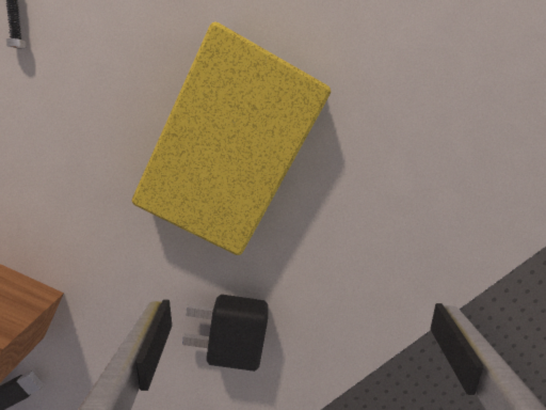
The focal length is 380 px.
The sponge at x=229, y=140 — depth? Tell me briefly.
20.2 centimeters, roughly.
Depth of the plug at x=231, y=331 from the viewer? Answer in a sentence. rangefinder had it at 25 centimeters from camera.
The camera is 25 centimeters from the plug at x=231, y=331.
